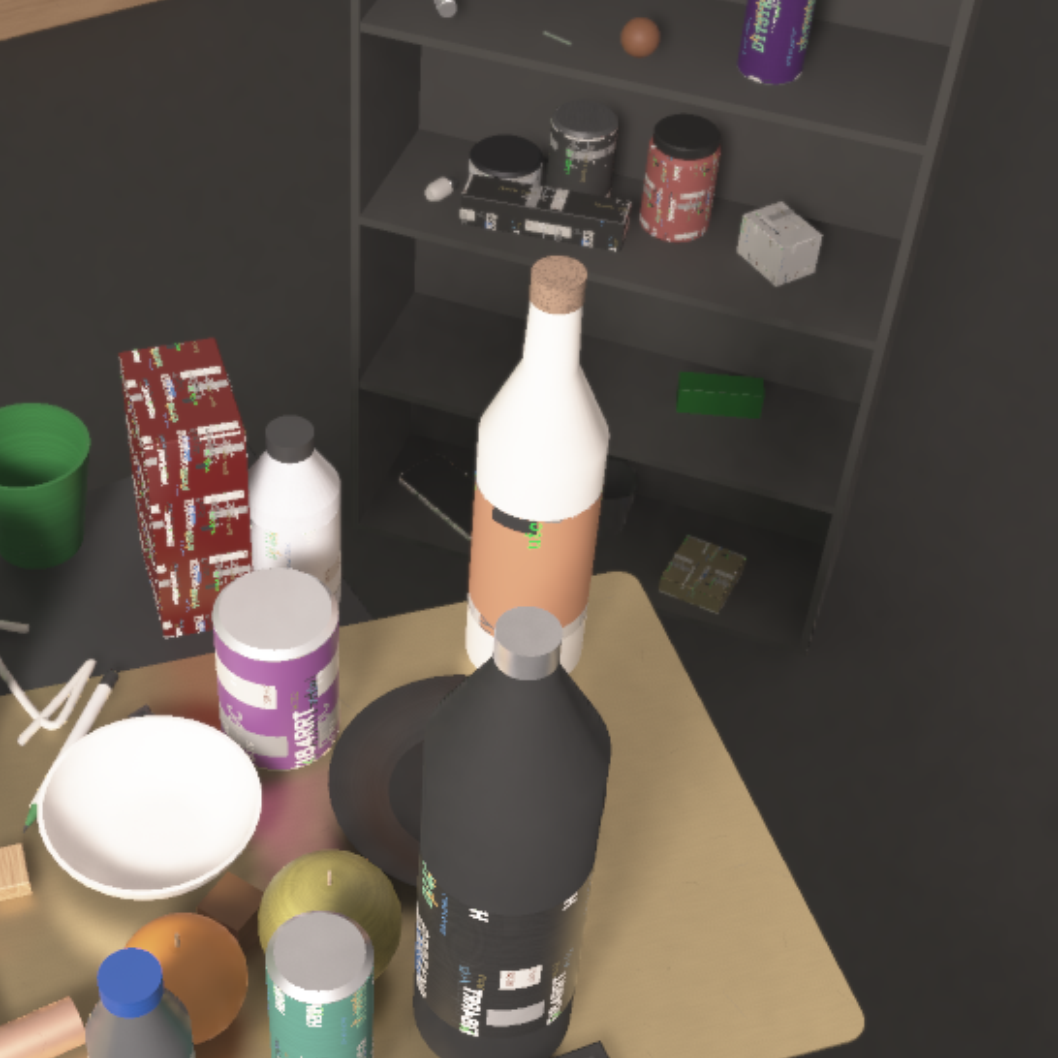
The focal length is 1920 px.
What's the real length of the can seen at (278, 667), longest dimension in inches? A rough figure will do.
5 inches
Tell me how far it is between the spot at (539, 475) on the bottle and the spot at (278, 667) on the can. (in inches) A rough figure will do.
7 inches
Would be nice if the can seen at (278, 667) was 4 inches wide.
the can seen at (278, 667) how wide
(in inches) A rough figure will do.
3 inches
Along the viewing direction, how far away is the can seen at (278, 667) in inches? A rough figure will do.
44 inches
